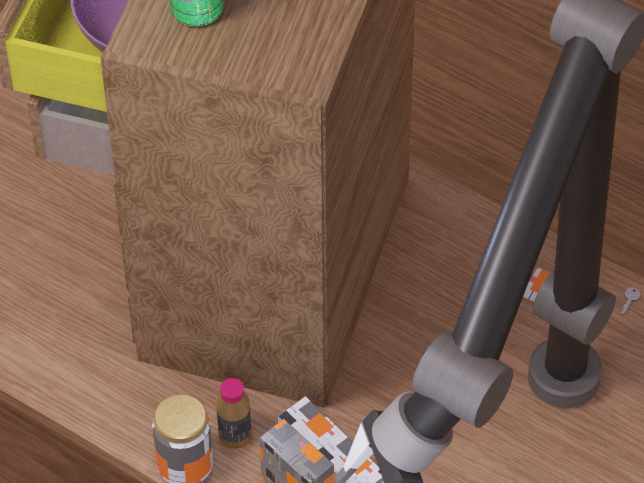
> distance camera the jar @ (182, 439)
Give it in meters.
2.85 m
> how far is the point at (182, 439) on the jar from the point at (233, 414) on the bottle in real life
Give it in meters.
0.09 m
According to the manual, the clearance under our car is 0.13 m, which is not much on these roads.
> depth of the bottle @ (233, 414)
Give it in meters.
2.91 m
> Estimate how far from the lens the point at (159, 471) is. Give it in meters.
2.94 m
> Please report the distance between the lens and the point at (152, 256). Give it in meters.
2.86 m
